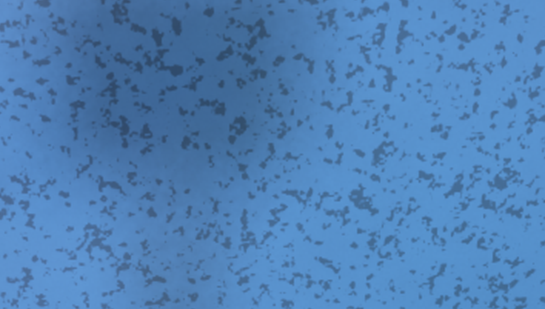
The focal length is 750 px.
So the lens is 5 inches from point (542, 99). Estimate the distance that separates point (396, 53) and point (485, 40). about 0.5 inches
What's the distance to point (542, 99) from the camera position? 5 inches
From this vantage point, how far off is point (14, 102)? about 4.4 inches
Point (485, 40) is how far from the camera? about 4.8 inches
